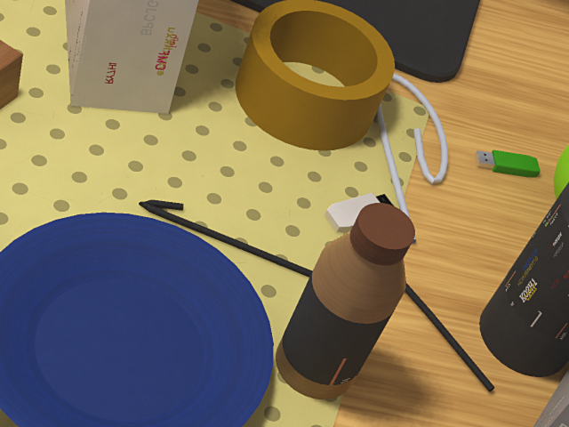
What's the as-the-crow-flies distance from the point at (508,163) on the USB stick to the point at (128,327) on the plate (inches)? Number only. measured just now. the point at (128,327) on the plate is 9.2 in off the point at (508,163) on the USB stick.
9.2

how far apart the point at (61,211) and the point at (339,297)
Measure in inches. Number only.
5.6

